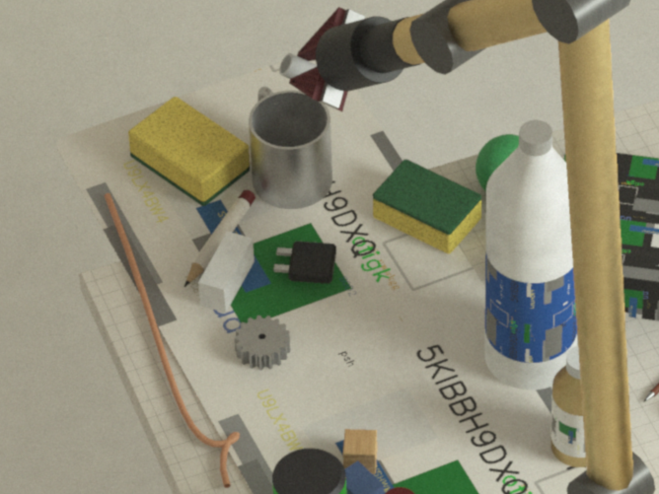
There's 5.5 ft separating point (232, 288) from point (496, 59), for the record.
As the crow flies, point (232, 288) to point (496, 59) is 5.5 ft.
